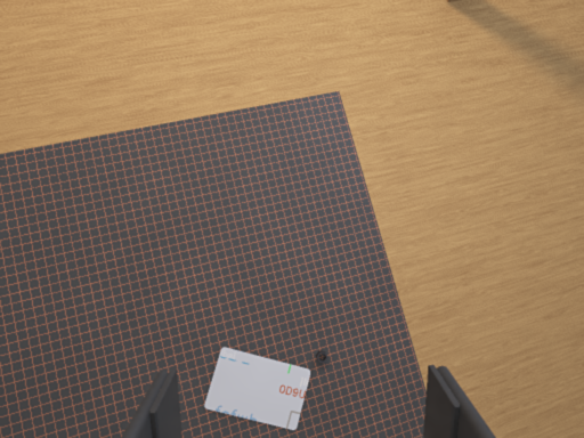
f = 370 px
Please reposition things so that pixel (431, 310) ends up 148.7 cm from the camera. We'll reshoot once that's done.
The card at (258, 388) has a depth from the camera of 34 cm.
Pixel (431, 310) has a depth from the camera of 125.2 cm.
